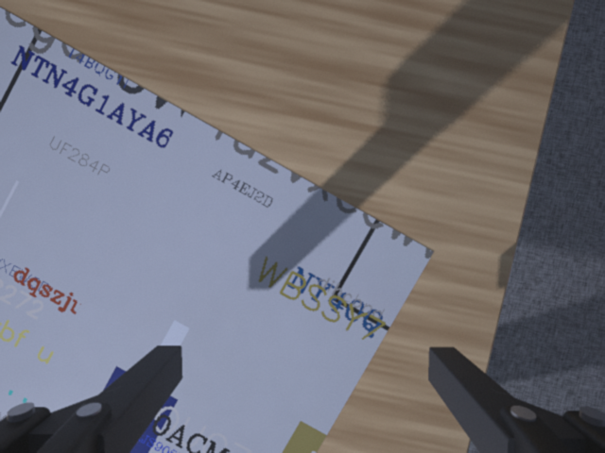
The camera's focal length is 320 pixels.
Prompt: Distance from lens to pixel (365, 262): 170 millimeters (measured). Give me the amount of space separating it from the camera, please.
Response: 170 millimeters

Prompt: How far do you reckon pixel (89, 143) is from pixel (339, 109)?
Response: 134 millimeters

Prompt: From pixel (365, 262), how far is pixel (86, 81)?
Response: 176 millimeters

